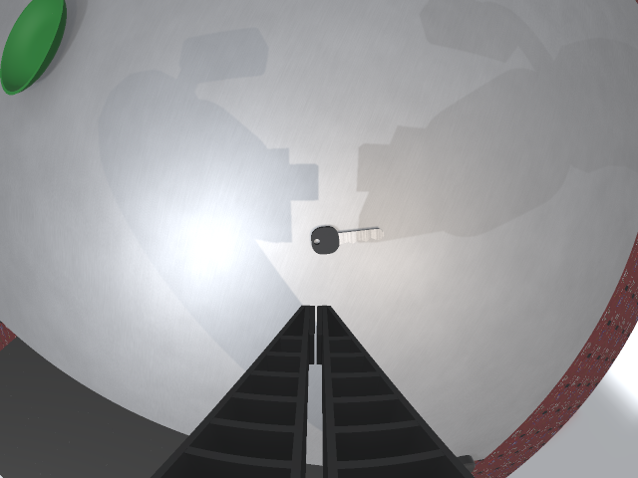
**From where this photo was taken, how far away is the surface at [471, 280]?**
About 0.197 m.

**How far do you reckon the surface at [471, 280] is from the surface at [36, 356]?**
~0.795 m

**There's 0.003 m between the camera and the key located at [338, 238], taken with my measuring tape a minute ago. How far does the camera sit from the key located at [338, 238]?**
0.003 m can't be right. It looks like about 0.177 m.

